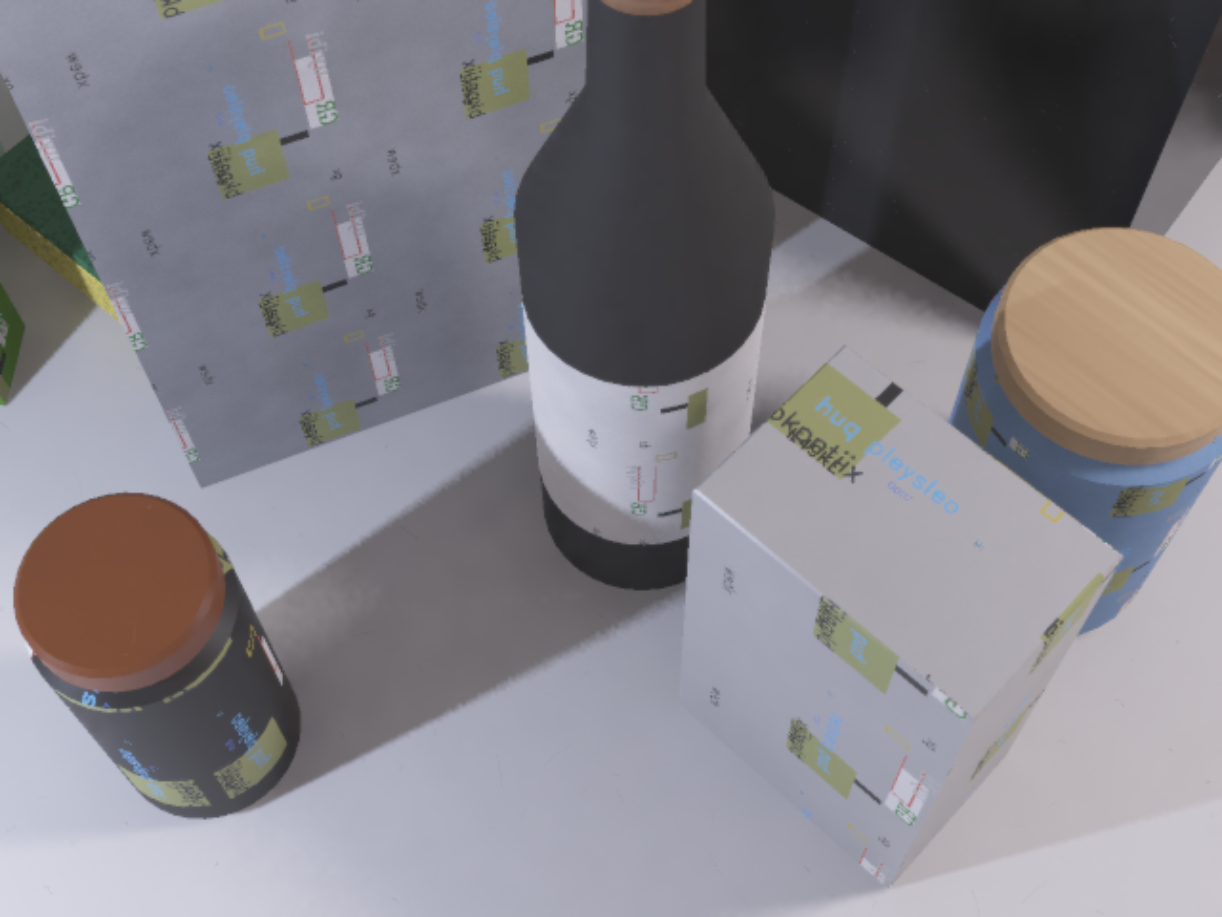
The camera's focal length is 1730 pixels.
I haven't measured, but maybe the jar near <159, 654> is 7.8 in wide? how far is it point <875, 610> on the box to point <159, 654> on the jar Approx. 7.9 in.
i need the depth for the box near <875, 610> Approx. 18.1 in.
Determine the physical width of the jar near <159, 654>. Approx. 2.4 in.
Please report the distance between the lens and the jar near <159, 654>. Approx. 19.4 in.
